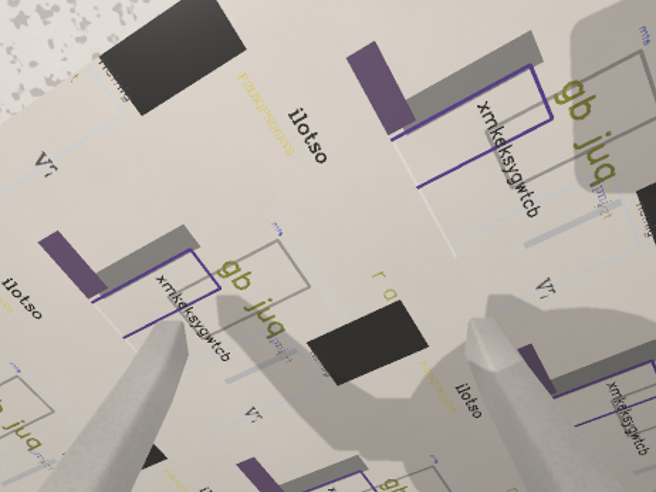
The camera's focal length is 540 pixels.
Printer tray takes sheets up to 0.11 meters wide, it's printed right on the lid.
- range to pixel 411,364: 0.169 meters
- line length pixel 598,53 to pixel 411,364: 0.1 meters
